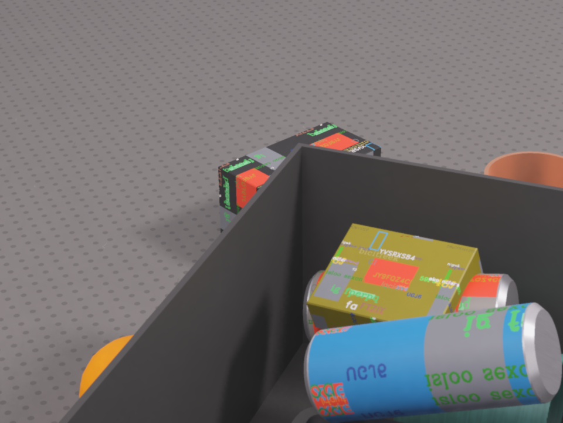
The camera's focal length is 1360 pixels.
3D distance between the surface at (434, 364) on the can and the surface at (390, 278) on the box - 152 mm.
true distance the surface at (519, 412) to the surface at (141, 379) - 246 mm.
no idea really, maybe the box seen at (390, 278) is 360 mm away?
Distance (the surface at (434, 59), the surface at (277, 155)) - 408 mm.
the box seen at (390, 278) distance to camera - 866 mm.
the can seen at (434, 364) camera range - 719 mm.
